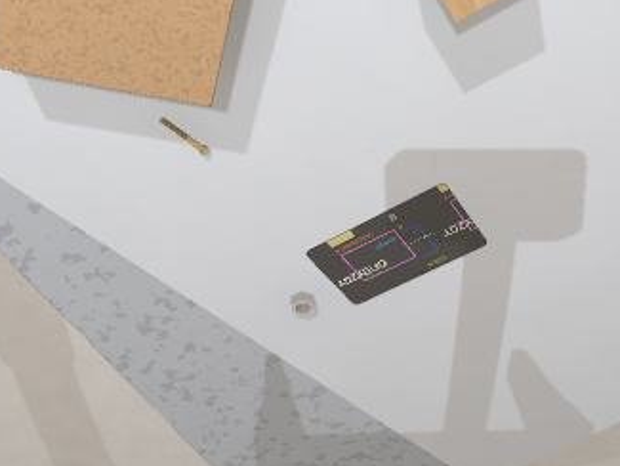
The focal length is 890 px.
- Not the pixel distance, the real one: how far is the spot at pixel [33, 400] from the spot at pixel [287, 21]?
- about 64.9 in
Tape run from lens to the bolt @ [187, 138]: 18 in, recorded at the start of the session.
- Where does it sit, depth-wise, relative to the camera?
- 18 in
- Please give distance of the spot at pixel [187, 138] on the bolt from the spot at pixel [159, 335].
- about 6.6 in
